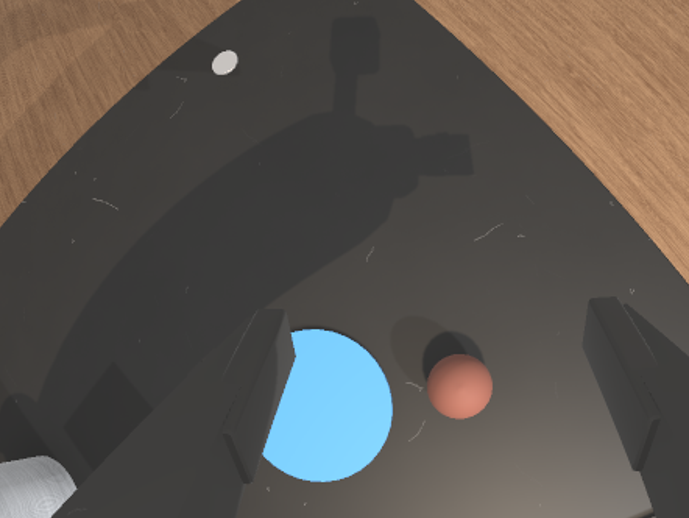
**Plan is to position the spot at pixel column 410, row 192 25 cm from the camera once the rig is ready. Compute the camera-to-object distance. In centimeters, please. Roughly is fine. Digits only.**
34

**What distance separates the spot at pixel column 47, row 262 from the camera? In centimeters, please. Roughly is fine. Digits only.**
39

